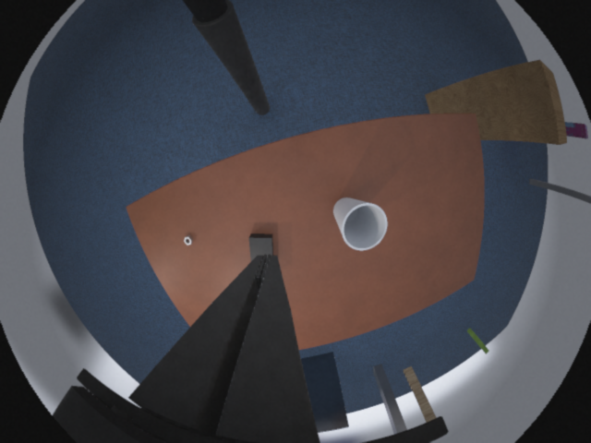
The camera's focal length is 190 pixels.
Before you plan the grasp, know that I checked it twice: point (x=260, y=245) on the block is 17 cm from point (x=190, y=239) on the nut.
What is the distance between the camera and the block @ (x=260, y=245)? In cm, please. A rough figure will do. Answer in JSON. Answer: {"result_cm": 39}
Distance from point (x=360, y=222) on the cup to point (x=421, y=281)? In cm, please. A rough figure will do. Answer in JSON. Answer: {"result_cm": 31}
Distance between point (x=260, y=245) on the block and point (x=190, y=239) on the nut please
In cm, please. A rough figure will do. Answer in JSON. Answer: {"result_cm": 17}
